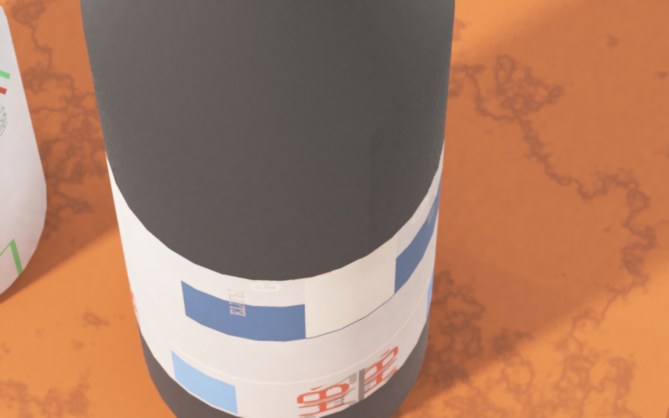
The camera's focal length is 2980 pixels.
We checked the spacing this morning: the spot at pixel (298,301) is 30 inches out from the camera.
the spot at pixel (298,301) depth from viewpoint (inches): 30
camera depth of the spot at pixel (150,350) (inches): 34
